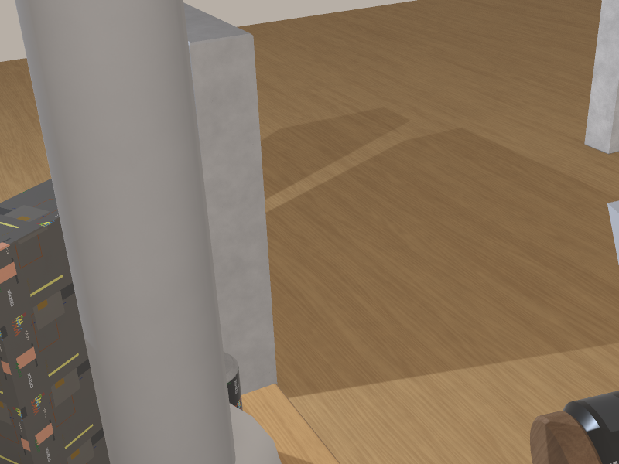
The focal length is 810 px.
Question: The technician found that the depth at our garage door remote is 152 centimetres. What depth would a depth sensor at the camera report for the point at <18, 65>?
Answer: Roughly 460 centimetres.

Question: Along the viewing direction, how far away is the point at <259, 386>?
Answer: Roughly 182 centimetres.

